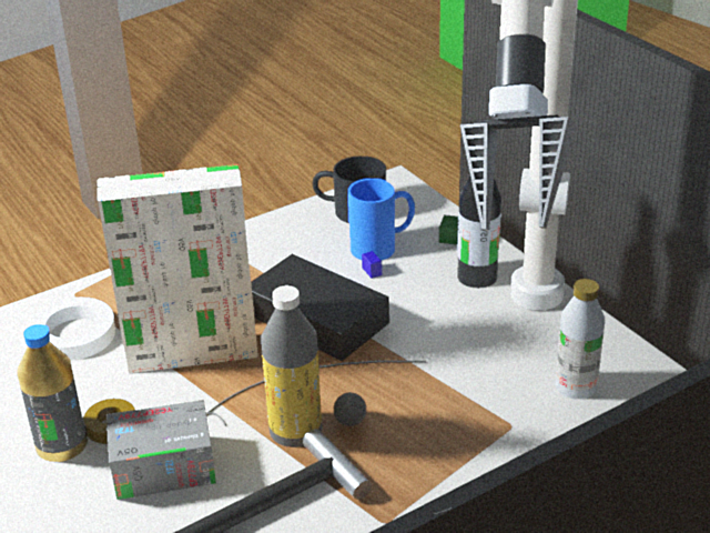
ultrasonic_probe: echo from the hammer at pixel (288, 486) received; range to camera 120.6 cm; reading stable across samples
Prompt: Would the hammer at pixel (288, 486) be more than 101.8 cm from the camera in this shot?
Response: Yes.

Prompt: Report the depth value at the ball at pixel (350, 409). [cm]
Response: The camera is 128.3 cm from the ball at pixel (350, 409).

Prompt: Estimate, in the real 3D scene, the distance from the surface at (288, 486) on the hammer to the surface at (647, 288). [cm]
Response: I get 61 cm.

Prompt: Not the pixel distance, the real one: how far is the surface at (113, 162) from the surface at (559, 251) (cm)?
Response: It comes to 145.9 cm.

